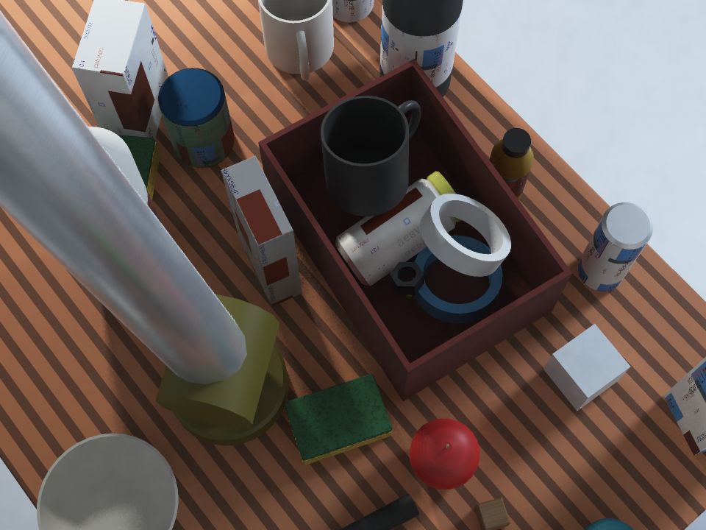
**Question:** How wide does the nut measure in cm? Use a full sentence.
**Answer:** The physical width of the nut comes out to 3.6 centimetres.

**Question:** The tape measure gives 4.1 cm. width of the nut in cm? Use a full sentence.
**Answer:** The nut measures 4.1 centimetres across.

